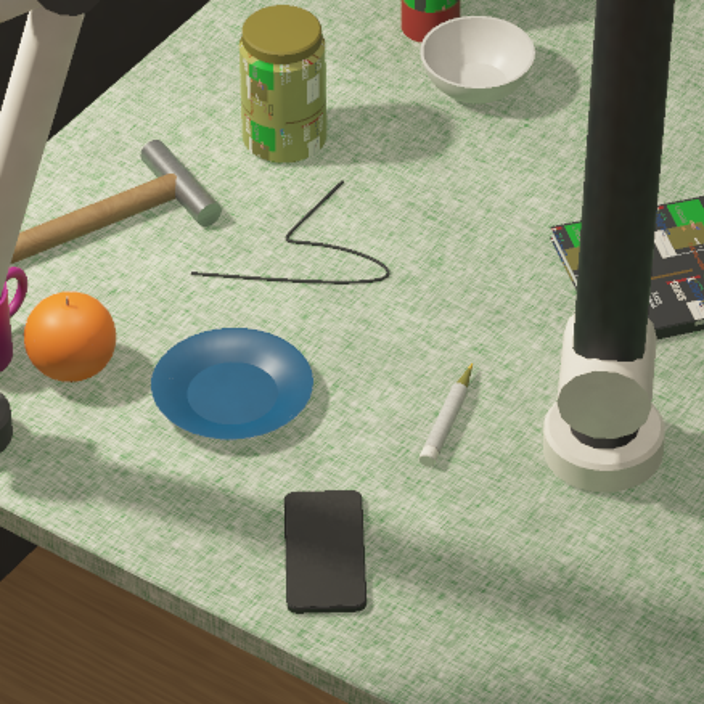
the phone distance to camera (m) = 3.5
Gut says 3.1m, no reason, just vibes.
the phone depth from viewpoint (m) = 3.5
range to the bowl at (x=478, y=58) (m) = 4
